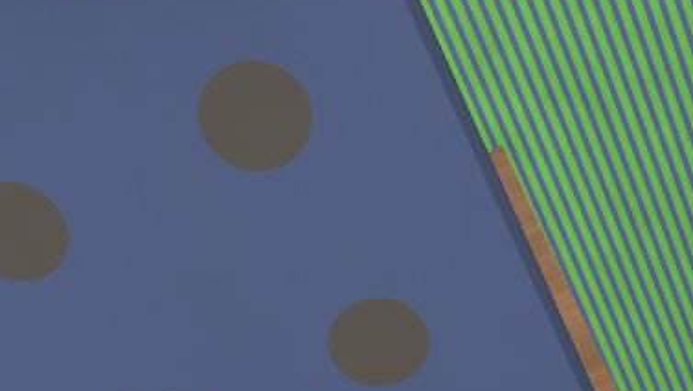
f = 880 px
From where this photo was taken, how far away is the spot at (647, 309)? 113.4 cm
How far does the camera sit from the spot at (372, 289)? 16.1 cm
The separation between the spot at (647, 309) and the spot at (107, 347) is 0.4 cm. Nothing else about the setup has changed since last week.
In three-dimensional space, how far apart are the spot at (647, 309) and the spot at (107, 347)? I think there's been a mix-up: it looks like 107.1 cm, not 0.4 cm.
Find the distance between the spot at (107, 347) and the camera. 16.6 cm
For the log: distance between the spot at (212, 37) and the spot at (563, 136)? 95.5 cm
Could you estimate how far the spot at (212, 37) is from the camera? 14.6 cm
